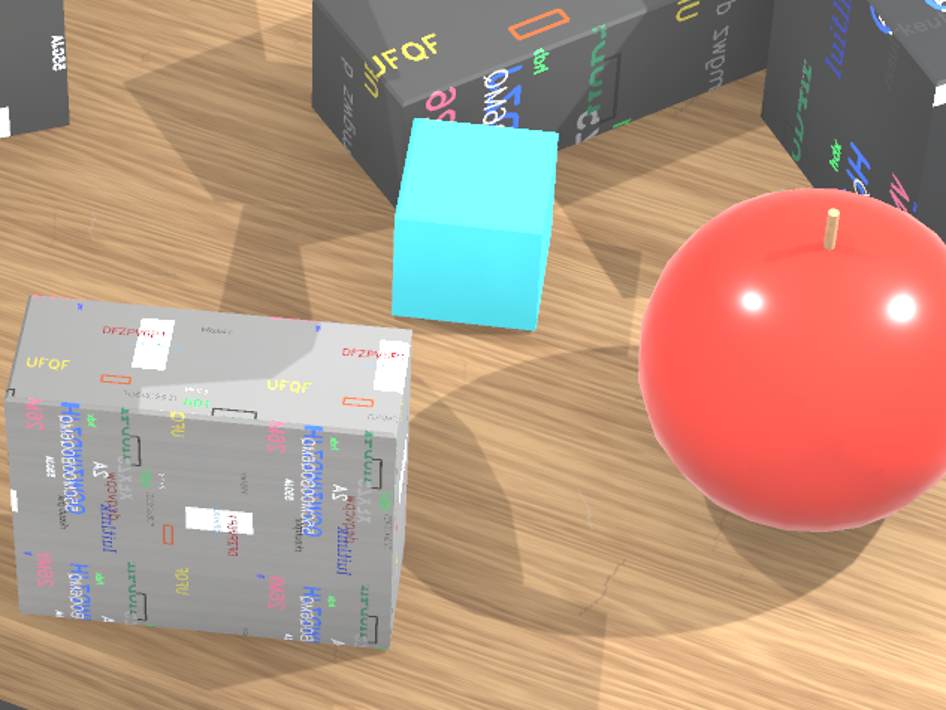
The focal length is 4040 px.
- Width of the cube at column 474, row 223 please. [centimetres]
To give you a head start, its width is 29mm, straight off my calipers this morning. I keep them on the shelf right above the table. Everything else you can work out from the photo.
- 2.9 centimetres
